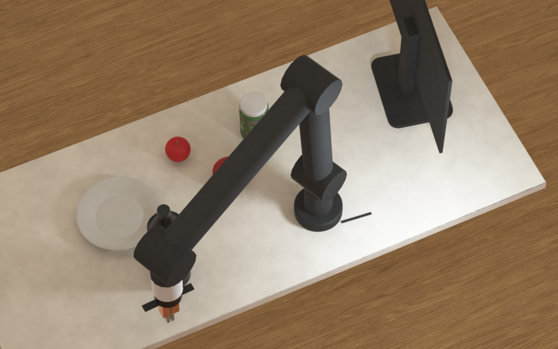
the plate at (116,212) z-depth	4.1 metres
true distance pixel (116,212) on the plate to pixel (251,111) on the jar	0.4 metres
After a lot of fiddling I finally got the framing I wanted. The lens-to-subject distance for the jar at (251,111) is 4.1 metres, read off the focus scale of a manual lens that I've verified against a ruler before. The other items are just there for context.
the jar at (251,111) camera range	4.1 metres
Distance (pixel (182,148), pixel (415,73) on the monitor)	0.6 metres
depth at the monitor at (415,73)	4.2 metres
